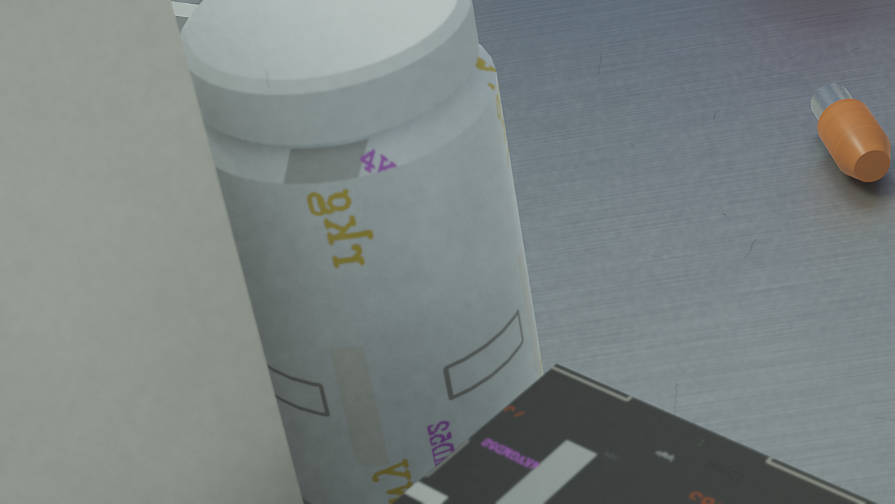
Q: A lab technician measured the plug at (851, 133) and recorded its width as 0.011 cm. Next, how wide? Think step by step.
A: 0.011 cm can't be right, so I'll go by the picture.
Depth ≈ 50.9 cm
Edge pixels: (827, 148), (874, 117)
Apparent size = √((874 - 827)² + (148 - 117)²) = 56 px
Focal length ≈ 1900 px
Actual size = depth · apparent size / focal length = 50.9 · 56 / 1900 = 1.5 cm
